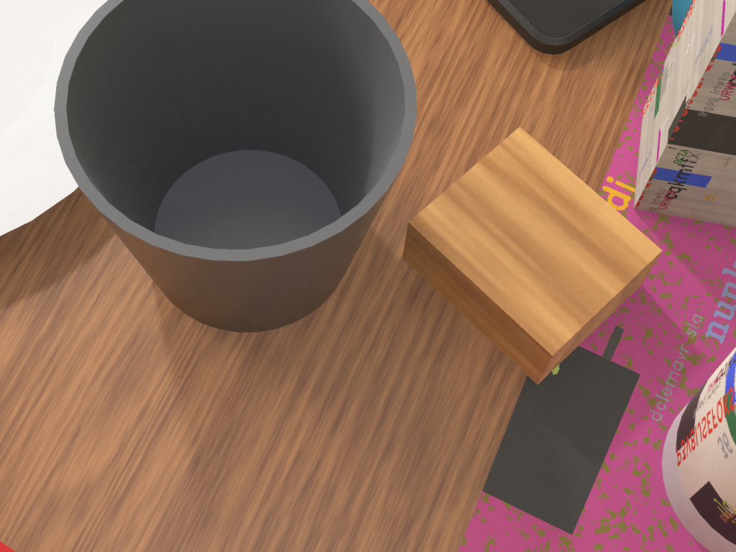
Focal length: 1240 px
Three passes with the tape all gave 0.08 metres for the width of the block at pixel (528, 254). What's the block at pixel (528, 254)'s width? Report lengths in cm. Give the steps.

Actual size: about 8.0 cm (your figure)
So the width is 8.0 cm.
